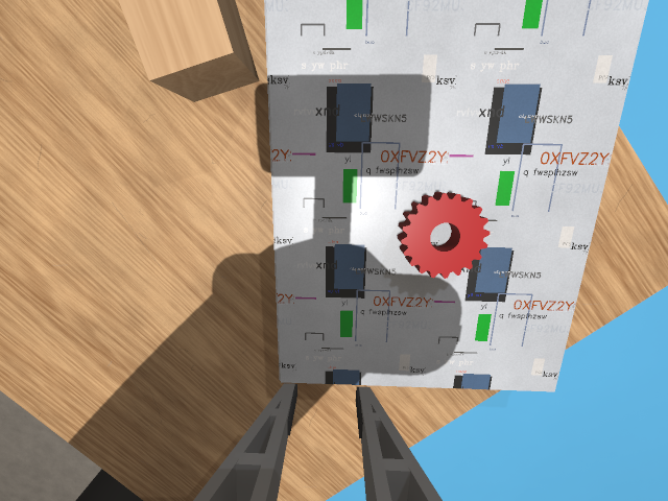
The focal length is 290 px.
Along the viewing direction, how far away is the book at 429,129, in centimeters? 13 cm
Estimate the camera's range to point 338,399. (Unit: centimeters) 19.2 cm
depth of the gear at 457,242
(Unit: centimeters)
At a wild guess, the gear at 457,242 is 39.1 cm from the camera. 13.1 cm
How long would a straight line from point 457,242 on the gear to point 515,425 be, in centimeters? 14.9 cm
